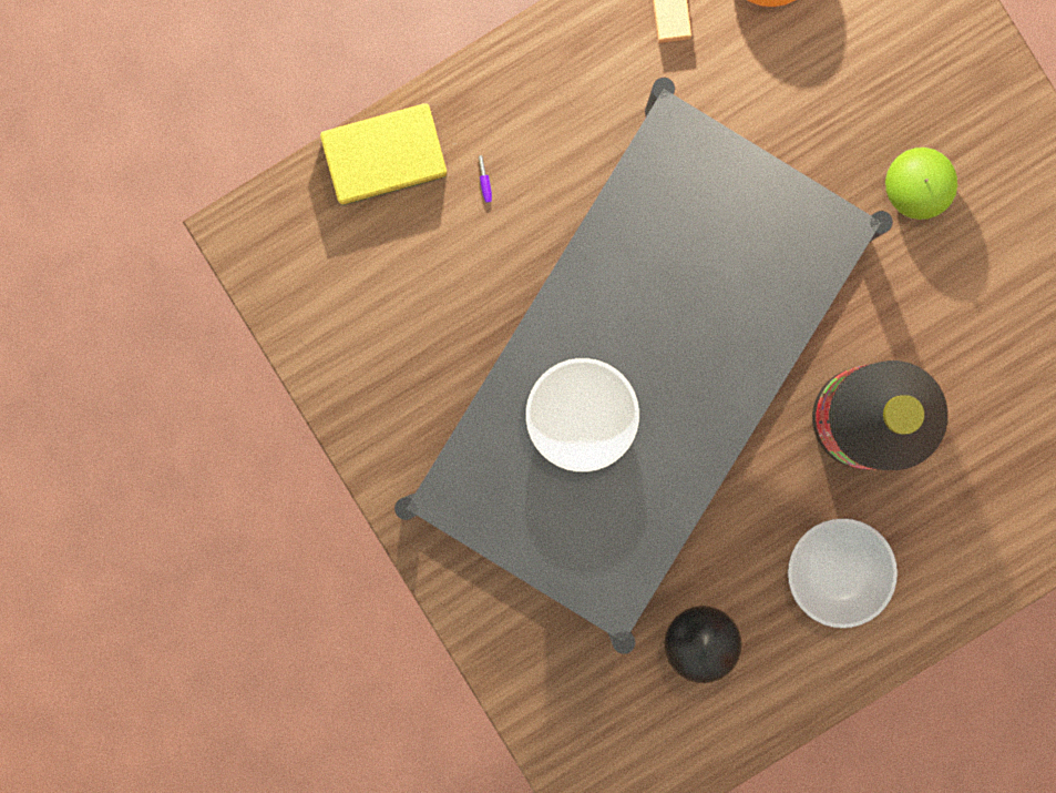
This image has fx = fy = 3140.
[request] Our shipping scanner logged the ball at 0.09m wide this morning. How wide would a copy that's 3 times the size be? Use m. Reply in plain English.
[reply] That would be 0.27m.
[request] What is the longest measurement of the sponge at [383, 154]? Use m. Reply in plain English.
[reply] 0.13m.
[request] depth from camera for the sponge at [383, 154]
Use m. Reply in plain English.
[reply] It's 3.7m away.
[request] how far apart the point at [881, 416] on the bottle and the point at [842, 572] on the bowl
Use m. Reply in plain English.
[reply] It comes to 0.43m.
